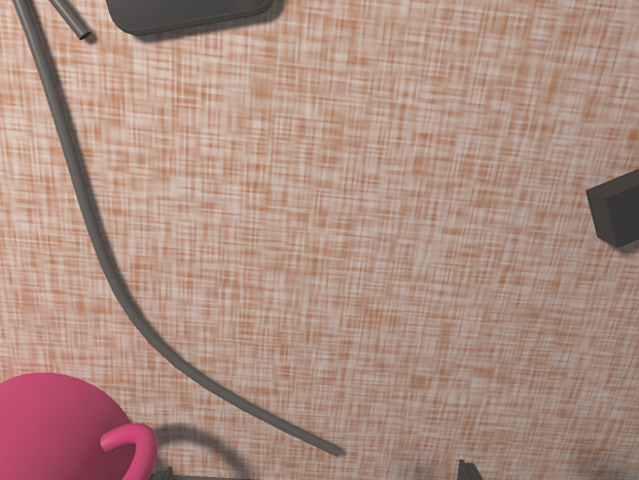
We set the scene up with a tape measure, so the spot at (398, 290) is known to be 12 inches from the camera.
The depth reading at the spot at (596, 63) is 10 inches.
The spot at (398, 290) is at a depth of 12 inches.
